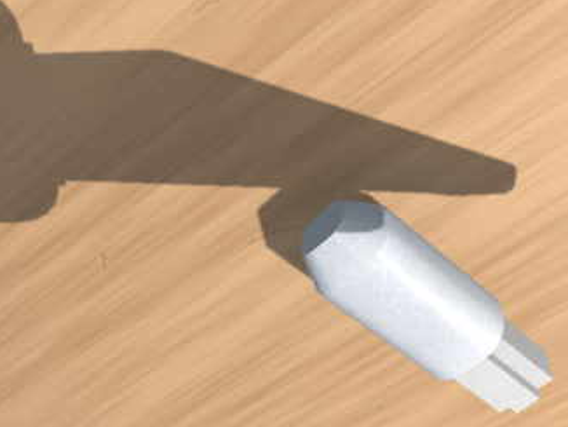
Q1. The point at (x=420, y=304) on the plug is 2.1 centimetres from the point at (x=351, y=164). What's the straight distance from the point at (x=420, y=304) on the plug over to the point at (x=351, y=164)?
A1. 2.1 centimetres

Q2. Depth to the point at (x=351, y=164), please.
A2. 11.1 centimetres

